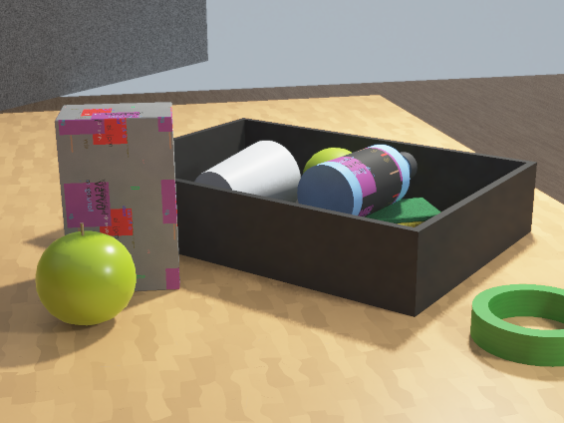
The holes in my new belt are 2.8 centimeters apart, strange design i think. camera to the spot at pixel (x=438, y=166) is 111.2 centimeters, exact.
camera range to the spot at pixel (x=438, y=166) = 111.2 centimeters
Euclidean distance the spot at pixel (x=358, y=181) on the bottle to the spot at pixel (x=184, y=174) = 32.8 centimeters
